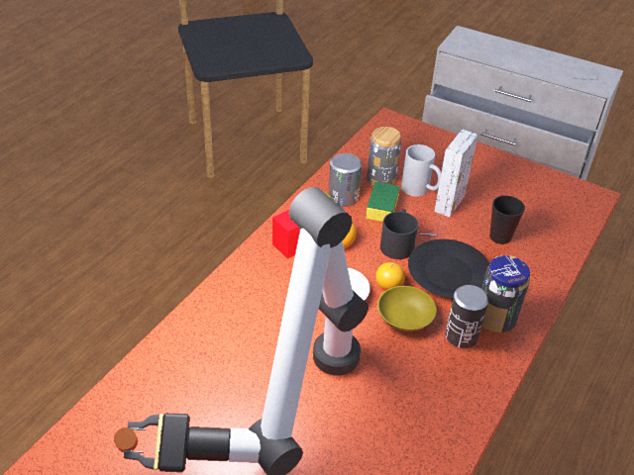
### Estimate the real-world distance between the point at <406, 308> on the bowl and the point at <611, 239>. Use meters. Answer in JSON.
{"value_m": 1.57}

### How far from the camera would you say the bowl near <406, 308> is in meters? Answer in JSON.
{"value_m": 1.65}

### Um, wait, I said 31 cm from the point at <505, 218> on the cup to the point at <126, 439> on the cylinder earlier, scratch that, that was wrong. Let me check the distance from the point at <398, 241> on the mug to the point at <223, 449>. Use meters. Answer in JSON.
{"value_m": 0.65}

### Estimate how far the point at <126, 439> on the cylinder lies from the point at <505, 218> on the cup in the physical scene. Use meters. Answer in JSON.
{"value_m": 0.94}

